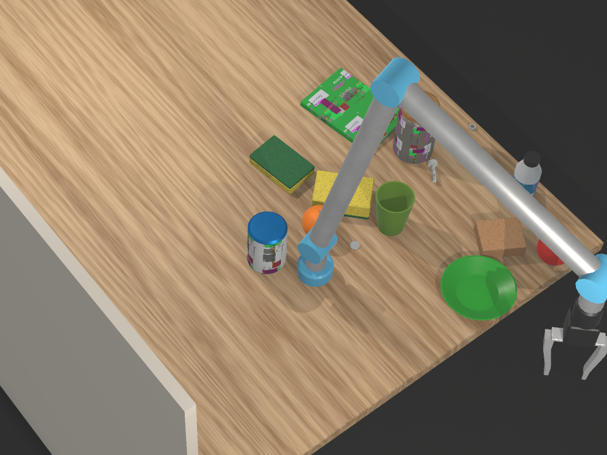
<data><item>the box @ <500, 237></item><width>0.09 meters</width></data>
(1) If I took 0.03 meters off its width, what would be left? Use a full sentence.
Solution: Going by the figure you gave, it's 0.06 meters.
